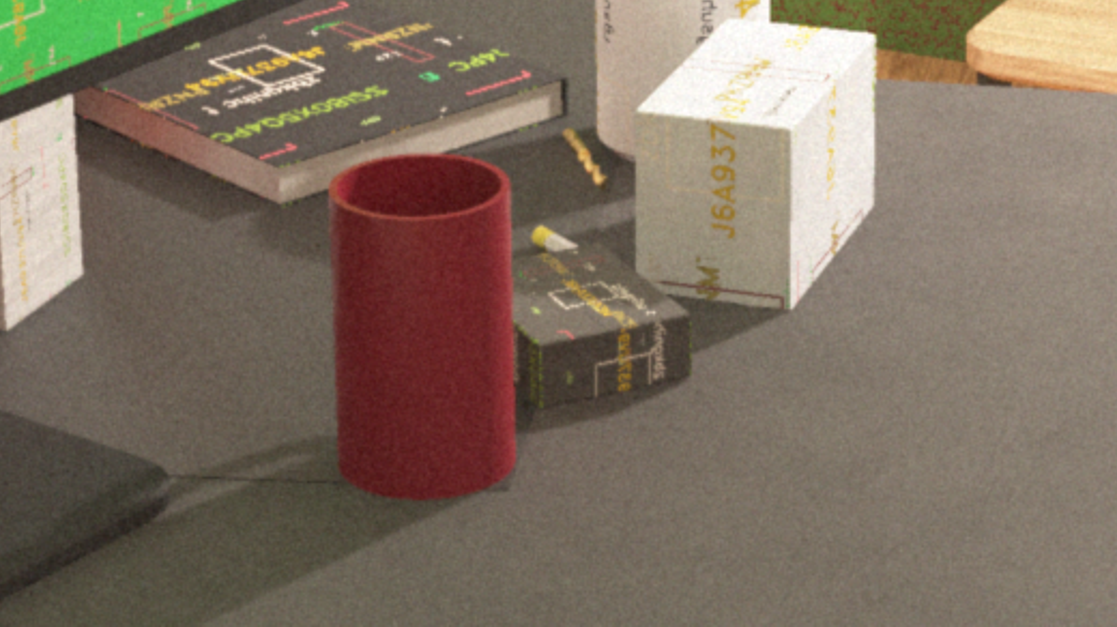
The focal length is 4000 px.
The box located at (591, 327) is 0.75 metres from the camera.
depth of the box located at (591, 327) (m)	0.75
